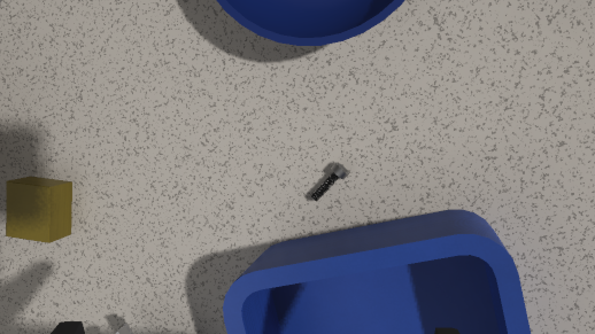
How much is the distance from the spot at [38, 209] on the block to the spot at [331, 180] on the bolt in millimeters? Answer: 136
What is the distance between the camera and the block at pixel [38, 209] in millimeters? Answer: 248
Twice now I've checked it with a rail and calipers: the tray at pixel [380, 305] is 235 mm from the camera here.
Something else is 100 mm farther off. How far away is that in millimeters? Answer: 335
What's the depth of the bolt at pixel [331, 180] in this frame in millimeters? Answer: 231
